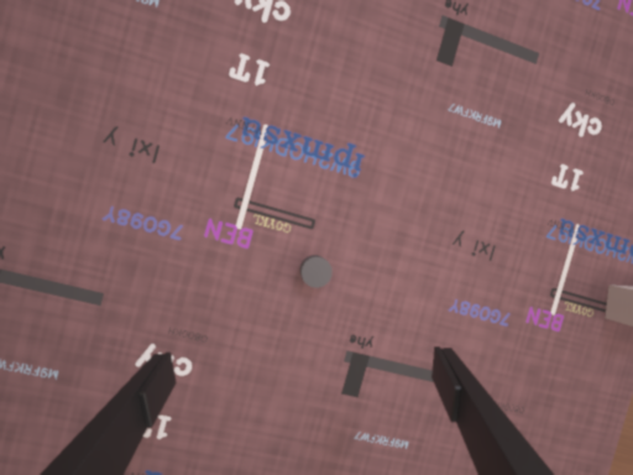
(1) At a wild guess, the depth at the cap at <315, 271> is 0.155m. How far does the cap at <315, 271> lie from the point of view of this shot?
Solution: 0.215m
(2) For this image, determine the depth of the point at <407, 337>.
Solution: 0.239m
